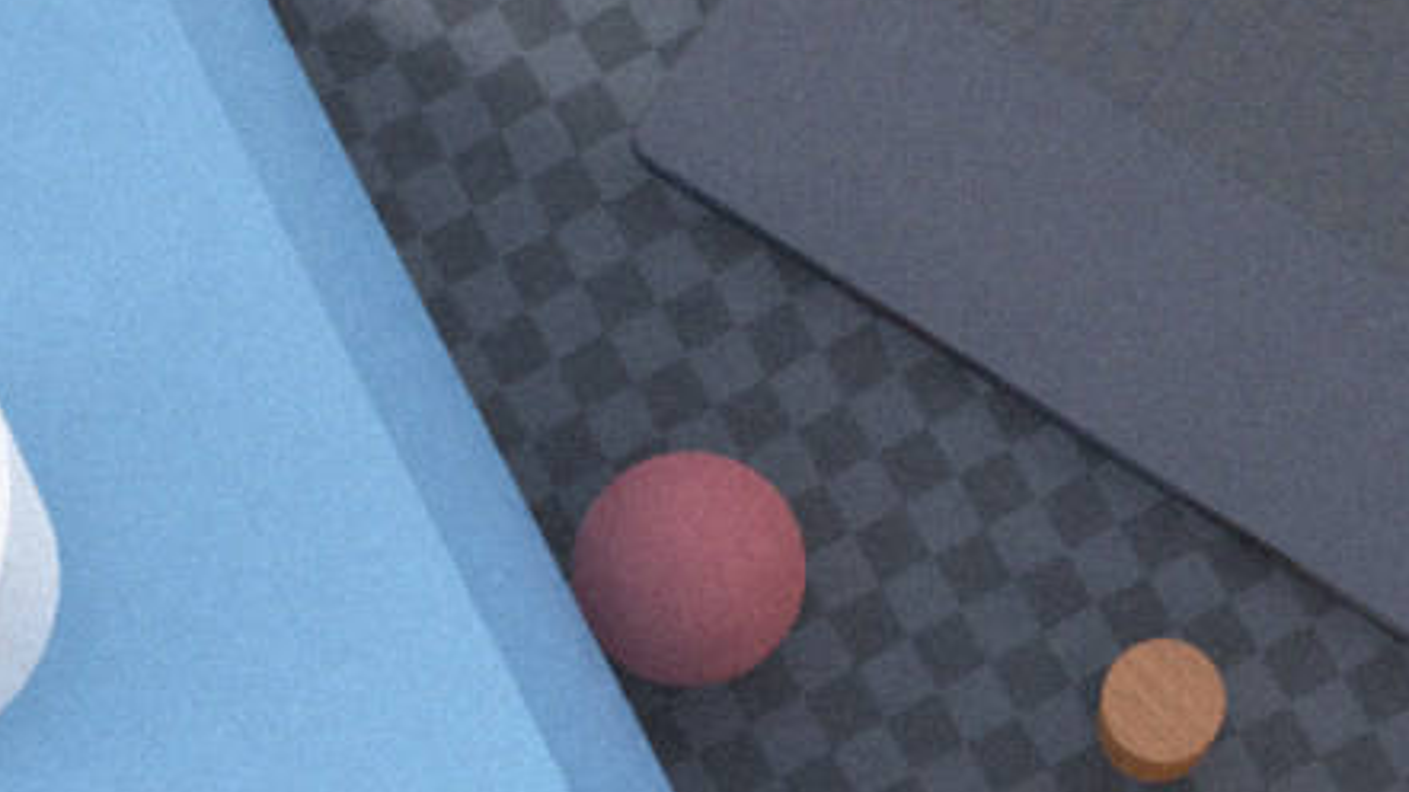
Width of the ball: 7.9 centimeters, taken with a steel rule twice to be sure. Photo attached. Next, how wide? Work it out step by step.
True size = 7.9 cm (as stated)
Answer: 7.9 cm
